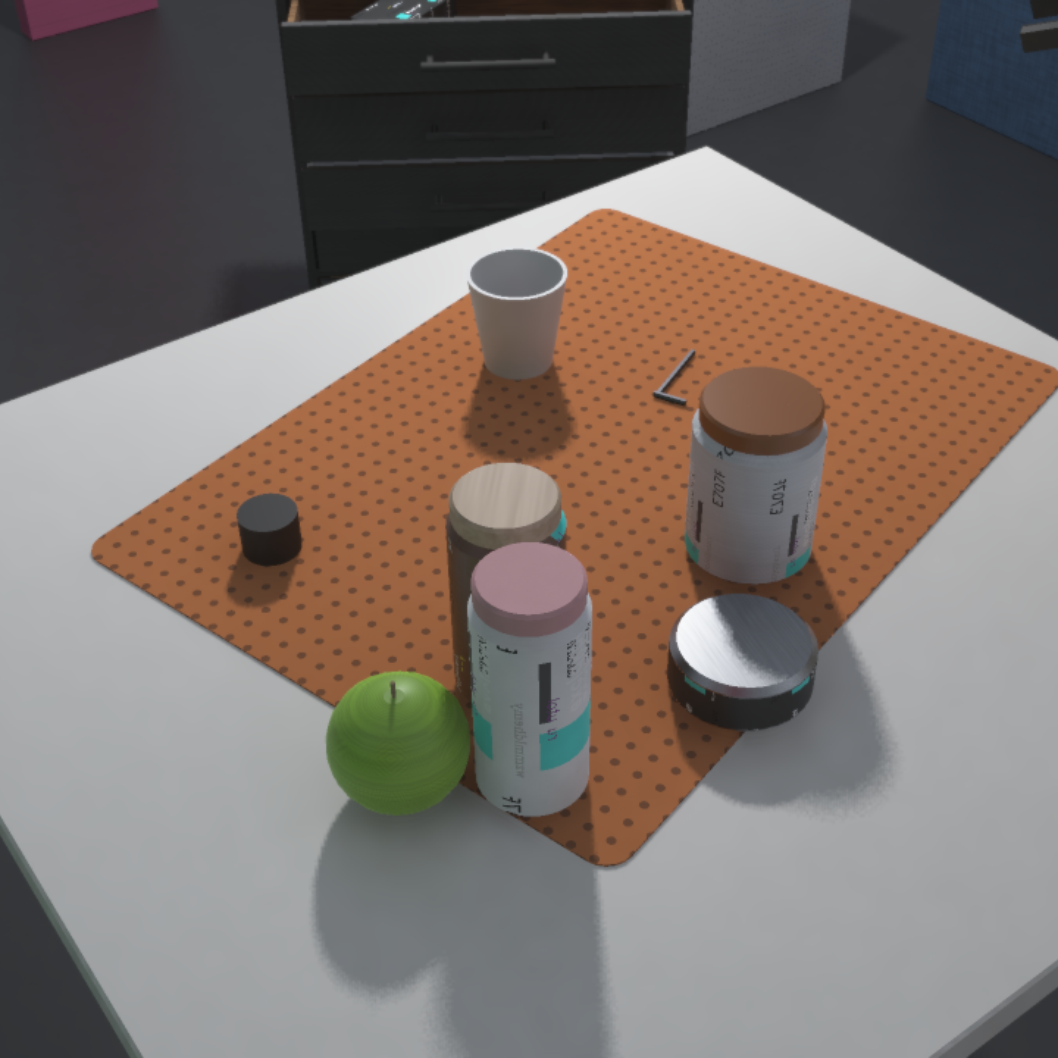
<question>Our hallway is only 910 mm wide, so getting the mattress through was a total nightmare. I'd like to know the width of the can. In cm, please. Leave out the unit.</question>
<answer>8.2</answer>
